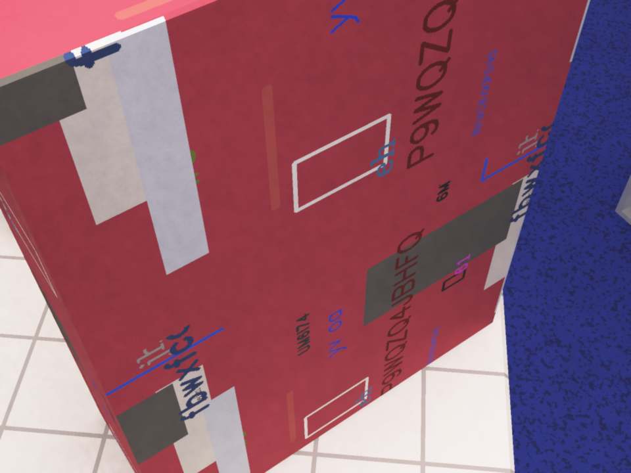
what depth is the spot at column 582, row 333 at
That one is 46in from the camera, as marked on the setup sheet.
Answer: 46in
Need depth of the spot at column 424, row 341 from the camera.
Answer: 10in
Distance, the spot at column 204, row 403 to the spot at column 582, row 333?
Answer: 42in
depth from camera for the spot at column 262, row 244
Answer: 6in
